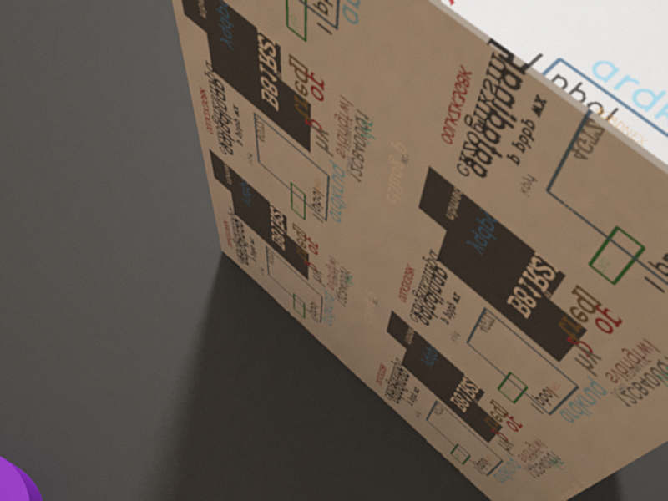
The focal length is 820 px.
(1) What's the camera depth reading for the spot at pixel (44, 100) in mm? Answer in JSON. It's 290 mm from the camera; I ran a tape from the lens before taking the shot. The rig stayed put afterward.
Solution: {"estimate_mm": 290}
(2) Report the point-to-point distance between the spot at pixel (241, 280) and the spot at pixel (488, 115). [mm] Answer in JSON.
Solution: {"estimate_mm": 159}
